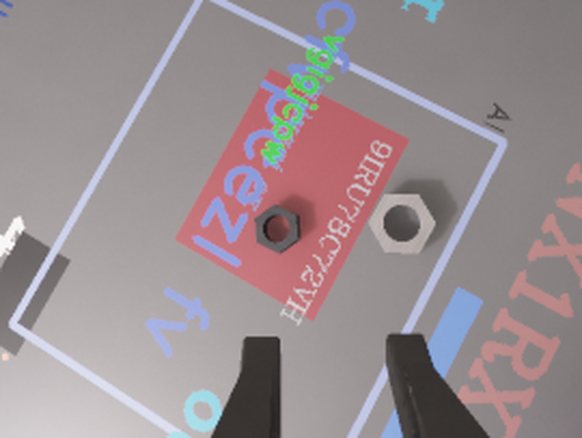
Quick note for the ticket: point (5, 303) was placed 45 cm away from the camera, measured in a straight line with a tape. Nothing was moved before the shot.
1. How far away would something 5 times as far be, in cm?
225 cm
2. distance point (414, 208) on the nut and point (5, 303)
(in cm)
approx. 24.9 cm
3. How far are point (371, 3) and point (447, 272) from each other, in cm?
approx. 16.2 cm
